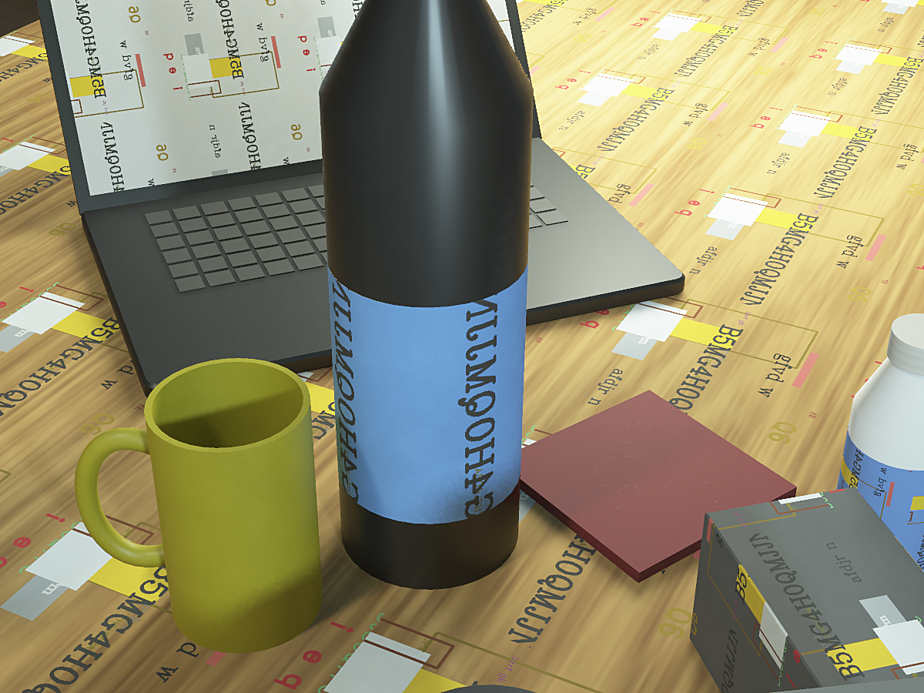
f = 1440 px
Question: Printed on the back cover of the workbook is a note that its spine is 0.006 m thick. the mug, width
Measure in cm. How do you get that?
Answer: Depth ≈ 63.3 cm
Endpoints: (81, 515), (316, 500)
Size in pixels = √((316 − 81)² + (515 − 500)²) = 235 px
True size = depth × size in pixels ÷ focal length = 63.3 × 235 ÷ 1440 = 10.3 cm
